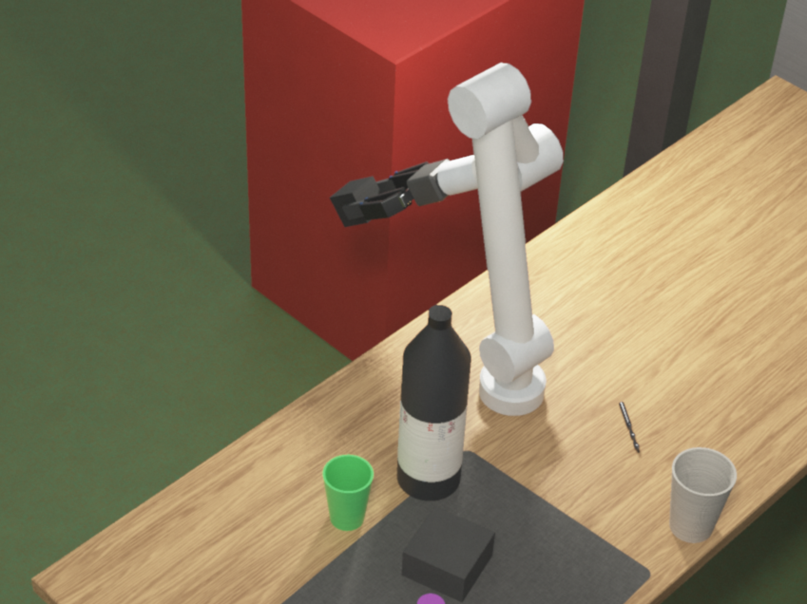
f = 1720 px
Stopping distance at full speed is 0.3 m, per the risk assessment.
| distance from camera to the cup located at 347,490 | 2.3 m |
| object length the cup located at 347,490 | 0.1 m |
